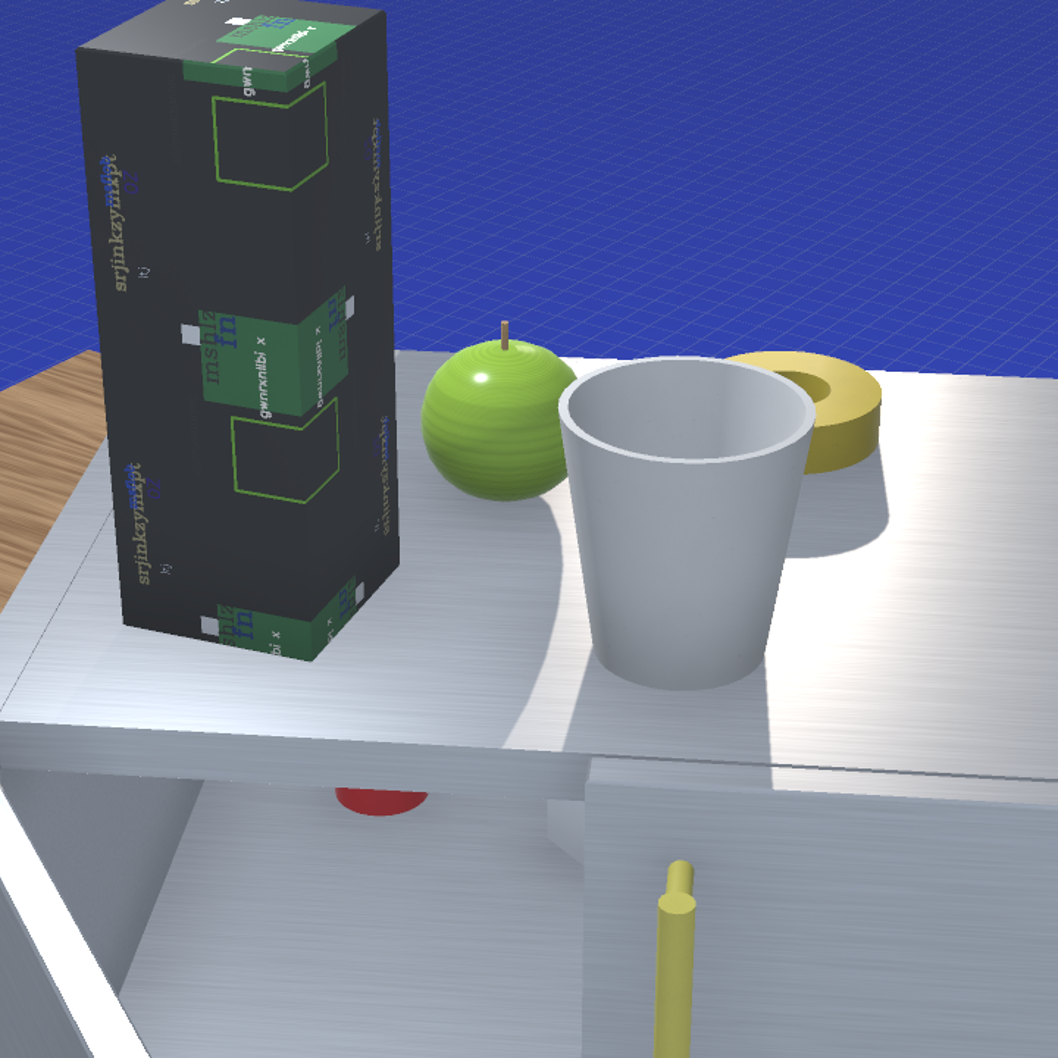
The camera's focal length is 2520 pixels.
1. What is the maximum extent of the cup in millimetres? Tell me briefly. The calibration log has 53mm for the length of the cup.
Along its longest axis, the cup measures 53mm.
